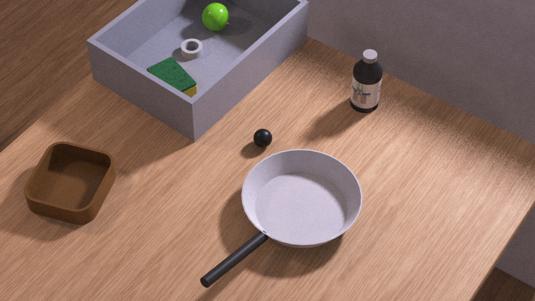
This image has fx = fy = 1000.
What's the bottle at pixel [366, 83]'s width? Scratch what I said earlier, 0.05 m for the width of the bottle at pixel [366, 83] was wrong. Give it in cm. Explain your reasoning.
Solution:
Distance from the camera ~ 211.8 cm
Endpoints: (352, 79), (381, 82)
Size in pixels = sqrt((381 - 352)**2 + (82 - 79)**2) = 29 px
Actual size = distance from the camera * size in pixels / focal length = 211.8 * 29 / 1000 = 6.1 cm
